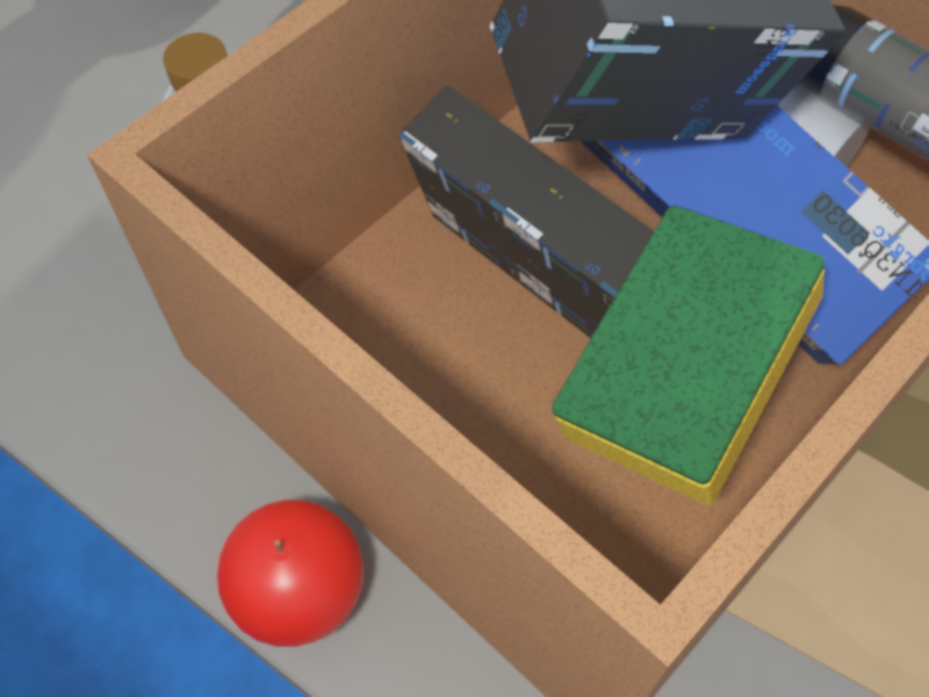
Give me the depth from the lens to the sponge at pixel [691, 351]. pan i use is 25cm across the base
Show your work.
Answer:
Physical span ≈ 11.3 cm
Edges: (626, 466), (750, 231)
Span in pixels = √((750 − 626)² + (466 − 231)²) = 266 px
Focal length ≈ 1060 px
Depth = focal length × physical span / span in pixels = 1060 × 11.3 / 266 = 45.0 cm
